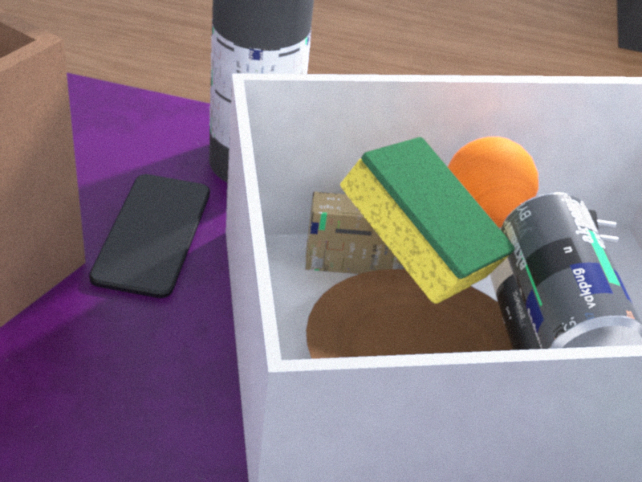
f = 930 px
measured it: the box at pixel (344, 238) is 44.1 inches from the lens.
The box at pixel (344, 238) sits 44.1 inches from the camera.
